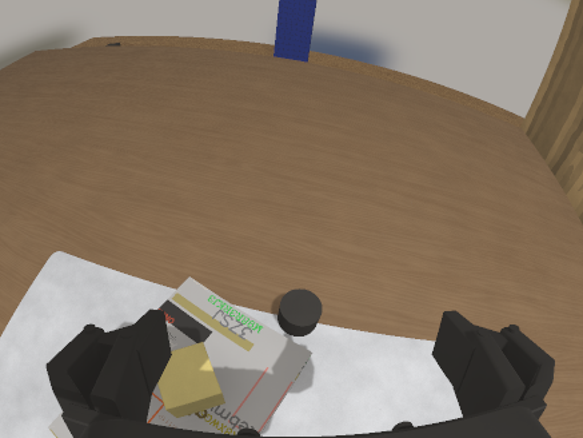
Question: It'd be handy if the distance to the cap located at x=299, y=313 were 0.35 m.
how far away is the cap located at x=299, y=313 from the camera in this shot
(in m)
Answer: Depth: 0.284 m.

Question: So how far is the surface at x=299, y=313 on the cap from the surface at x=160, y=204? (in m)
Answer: 0.235 m or so.

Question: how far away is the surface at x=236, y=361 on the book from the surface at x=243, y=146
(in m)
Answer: Roughly 0.353 m.

